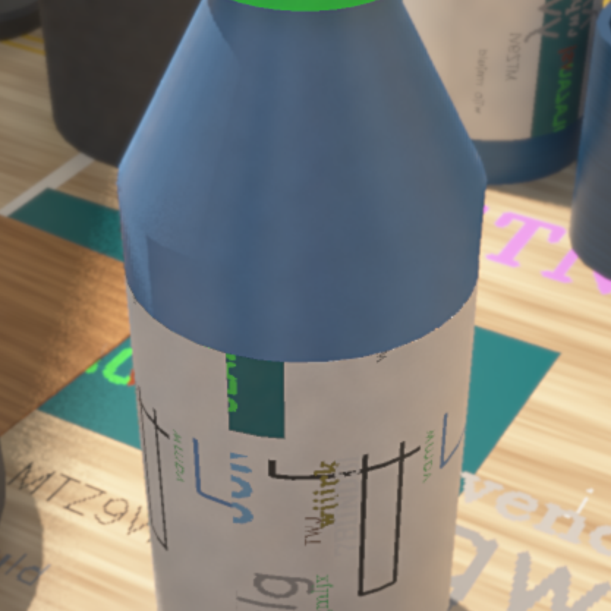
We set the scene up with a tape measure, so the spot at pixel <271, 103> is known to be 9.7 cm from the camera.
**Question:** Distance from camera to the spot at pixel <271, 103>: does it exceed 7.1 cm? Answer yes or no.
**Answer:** yes

